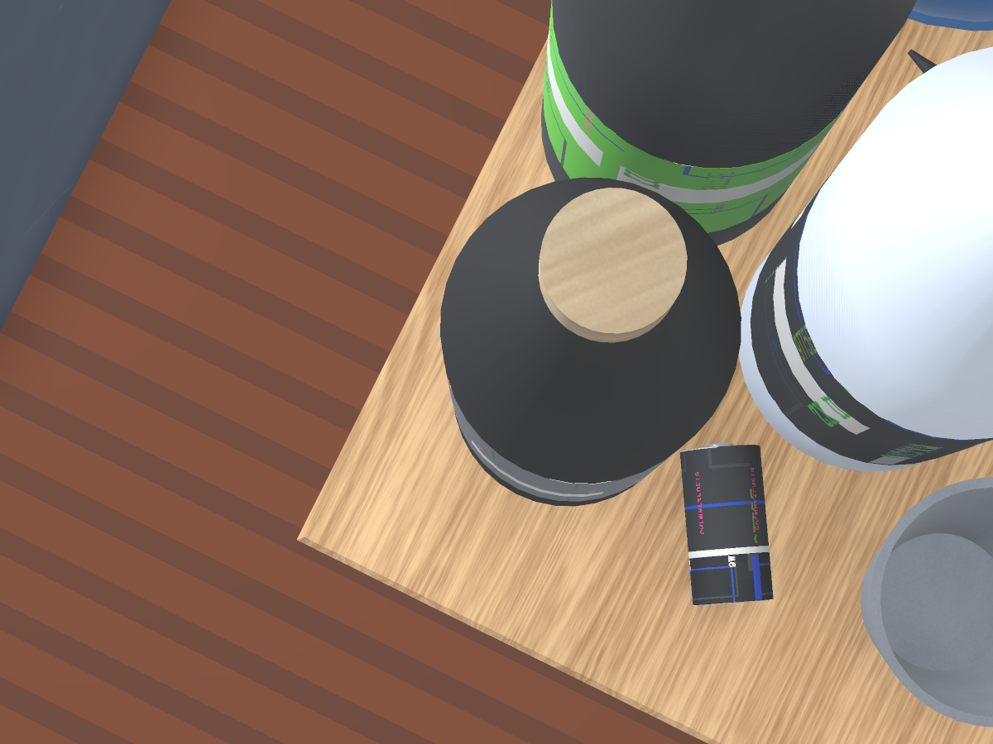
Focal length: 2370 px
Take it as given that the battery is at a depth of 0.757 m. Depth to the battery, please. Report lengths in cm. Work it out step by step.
Distance ≈ 75.7 cm, as given
There's nothing to calculate: the depth is 75.7 cm.
